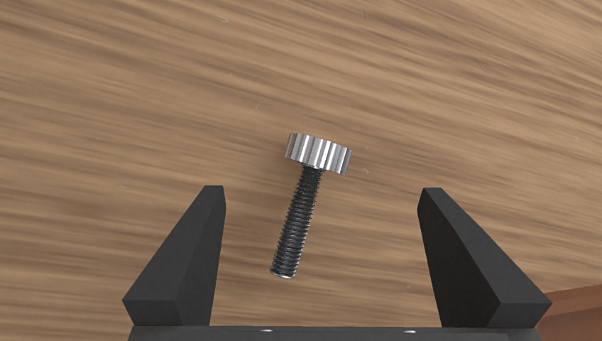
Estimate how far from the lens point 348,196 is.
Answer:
Approx. 186 mm
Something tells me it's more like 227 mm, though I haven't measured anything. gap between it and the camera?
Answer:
Approx. 186 mm
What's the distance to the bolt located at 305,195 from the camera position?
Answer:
Approx. 160 mm
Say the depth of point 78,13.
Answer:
Approx. 145 mm
